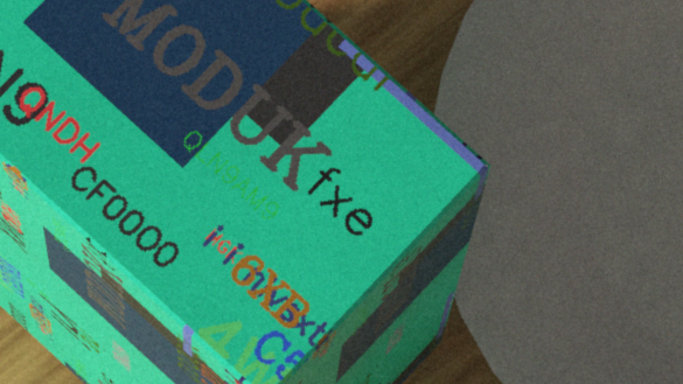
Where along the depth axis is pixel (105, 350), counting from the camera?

88.7 centimeters

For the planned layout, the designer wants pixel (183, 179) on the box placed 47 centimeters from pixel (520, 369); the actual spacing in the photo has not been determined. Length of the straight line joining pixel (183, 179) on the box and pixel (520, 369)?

16.6 centimeters

